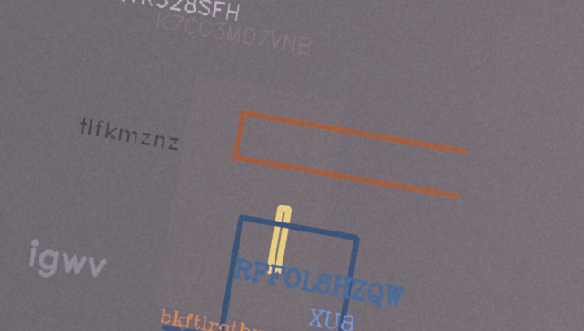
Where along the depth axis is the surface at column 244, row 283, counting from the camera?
Approx. 0.4 m.
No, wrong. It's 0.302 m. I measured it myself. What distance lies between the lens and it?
0.302 m.
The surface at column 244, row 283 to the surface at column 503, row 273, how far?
Approx. 0.051 m.
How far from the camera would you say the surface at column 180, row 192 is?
Approx. 0.303 m.
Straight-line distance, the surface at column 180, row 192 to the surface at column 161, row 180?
Approx. 0.004 m.
